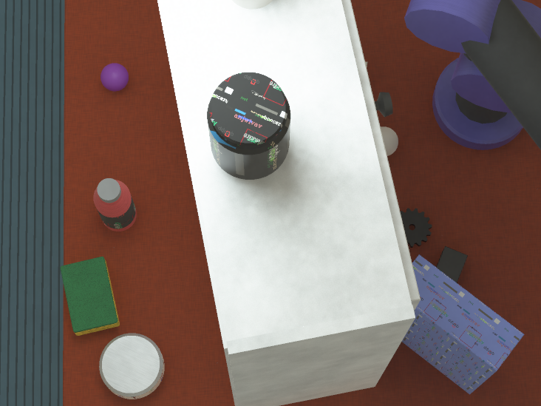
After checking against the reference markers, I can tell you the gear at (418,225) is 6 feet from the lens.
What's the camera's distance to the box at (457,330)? 5 feet.
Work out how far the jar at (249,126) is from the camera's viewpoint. 4 feet.
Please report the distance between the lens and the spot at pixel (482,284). 6 feet.
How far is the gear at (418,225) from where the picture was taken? 6 feet.
